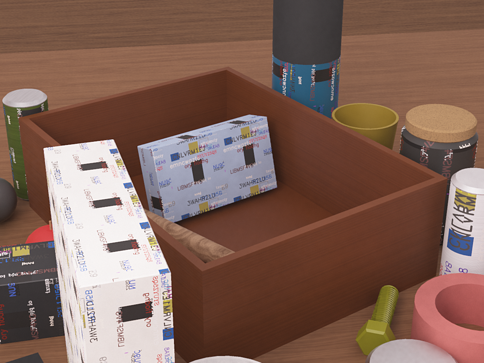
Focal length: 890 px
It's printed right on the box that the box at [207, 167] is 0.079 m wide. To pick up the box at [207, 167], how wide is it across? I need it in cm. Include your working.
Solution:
True span ~ 7.9 cm, as given
So the width is 7.9 cm.
